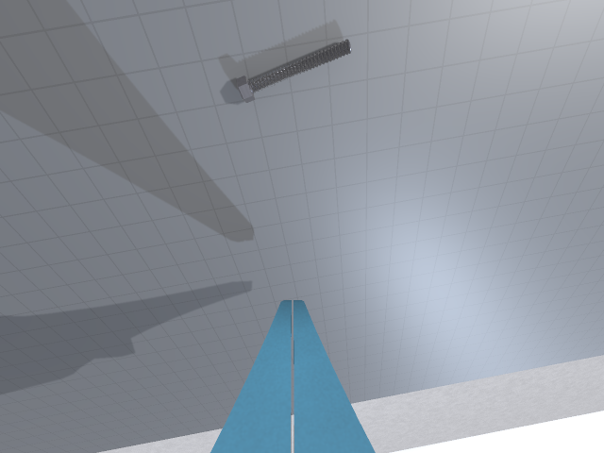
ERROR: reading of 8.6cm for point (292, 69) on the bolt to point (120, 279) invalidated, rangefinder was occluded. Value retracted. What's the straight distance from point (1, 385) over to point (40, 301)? Roughly 6.6cm.
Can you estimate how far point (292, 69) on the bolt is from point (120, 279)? Roughly 8.8cm.
